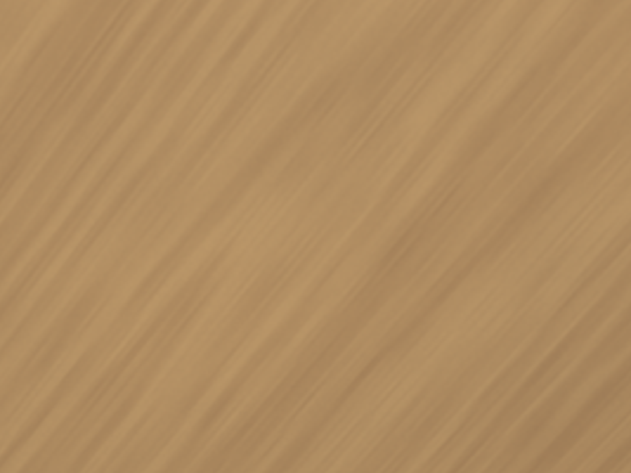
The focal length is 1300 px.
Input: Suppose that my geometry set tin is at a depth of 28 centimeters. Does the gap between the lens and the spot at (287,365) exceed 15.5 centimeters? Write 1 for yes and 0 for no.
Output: 1
